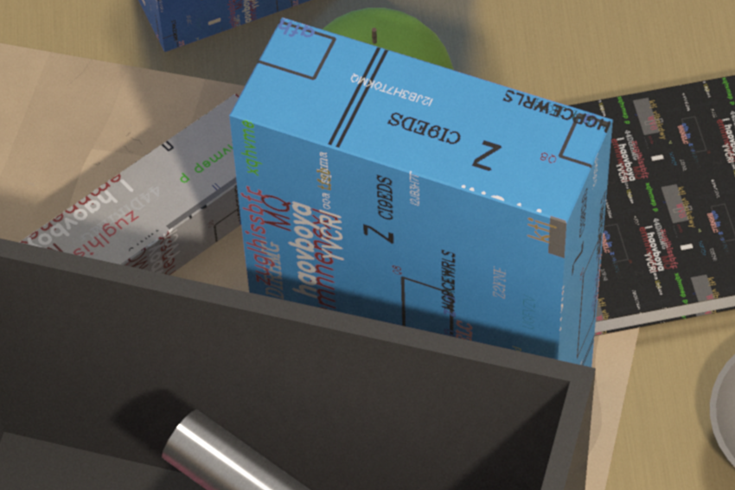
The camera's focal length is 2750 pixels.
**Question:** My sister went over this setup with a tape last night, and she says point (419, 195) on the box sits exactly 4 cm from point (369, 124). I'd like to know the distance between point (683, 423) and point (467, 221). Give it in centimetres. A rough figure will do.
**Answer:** 23

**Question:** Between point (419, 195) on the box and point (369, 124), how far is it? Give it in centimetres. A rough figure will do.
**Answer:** 4

